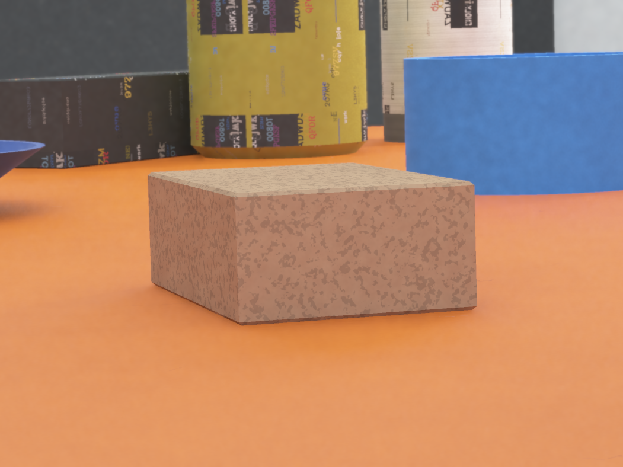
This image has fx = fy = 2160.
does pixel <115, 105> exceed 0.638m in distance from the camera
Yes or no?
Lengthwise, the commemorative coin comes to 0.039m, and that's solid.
Yes

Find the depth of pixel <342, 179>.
Approximately 0.468m

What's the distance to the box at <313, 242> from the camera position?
Approximately 0.443m

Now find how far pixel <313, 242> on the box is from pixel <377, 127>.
Approximately 0.871m

